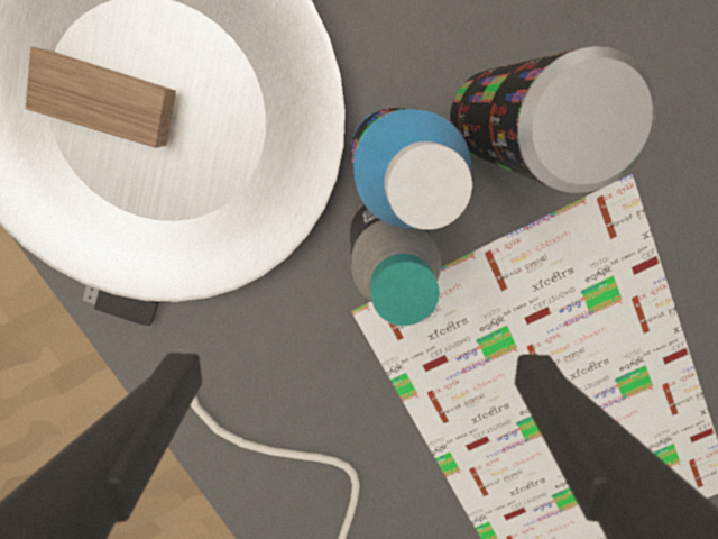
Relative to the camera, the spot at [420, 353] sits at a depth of 0.359 m.
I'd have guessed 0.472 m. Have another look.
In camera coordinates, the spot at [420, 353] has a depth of 0.359 m.
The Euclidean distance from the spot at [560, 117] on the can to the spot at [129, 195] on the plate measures 0.258 m.
